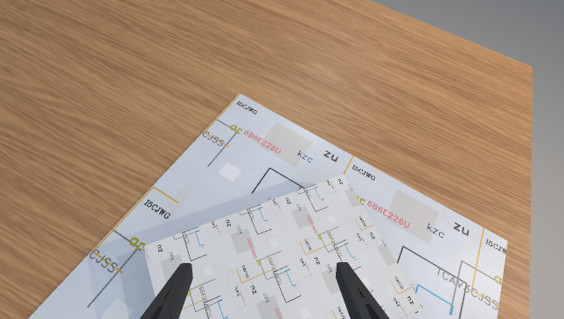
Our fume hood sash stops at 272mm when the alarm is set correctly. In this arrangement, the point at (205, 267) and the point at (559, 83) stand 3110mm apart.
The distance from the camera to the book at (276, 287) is 284mm.
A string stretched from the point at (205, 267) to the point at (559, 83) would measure 3110mm.
